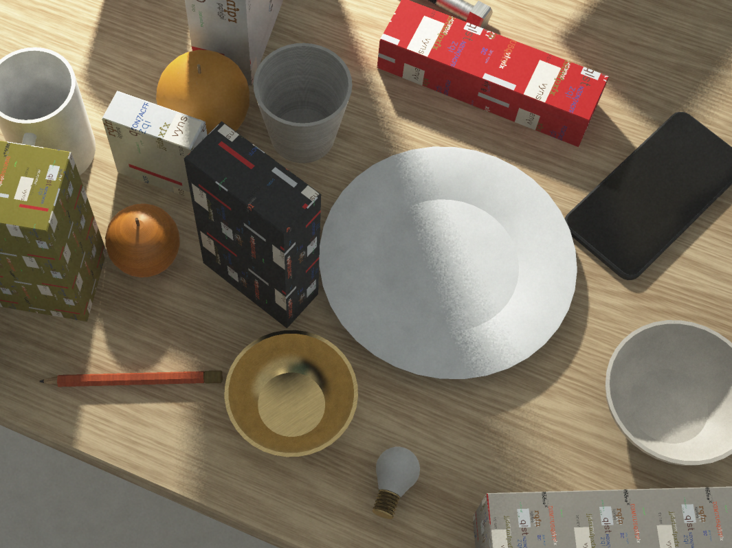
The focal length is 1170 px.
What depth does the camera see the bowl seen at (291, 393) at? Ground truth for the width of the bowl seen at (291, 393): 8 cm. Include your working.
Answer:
Real size = 8.0 cm (from the question)
Edge pixels: (225, 393), (357, 393)
Size in pixels = 357 - 225 = 132 px
Distance from the camera = focal length * real size / size in pixels = 1170 * 8.0 / 132 = 70.9 cm
